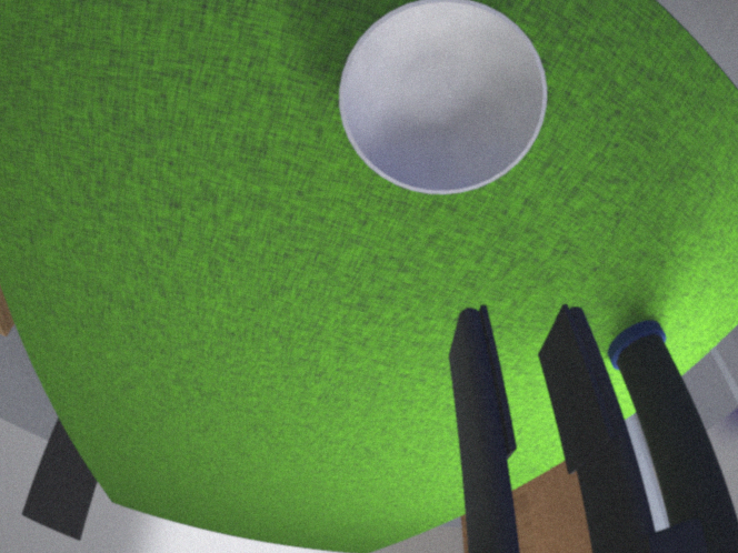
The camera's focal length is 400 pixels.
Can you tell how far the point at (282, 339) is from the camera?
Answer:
The point at (282, 339) sits about 467 mm away.
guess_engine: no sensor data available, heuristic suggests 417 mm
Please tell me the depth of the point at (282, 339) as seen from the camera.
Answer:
I'd estimate 467 mm.
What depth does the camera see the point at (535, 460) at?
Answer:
Roughly 748 mm.
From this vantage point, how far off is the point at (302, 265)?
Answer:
Depth: 392 mm.
